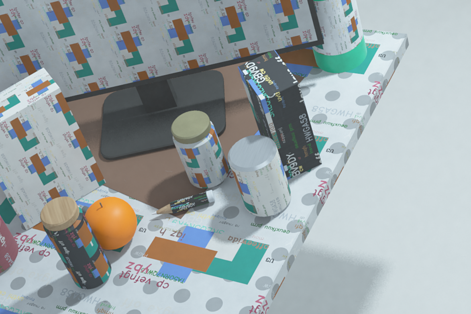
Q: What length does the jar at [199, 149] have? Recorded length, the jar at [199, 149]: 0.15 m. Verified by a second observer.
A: No need to estimate: it's 0.15 m.
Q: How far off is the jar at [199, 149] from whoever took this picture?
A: 1.96 m.
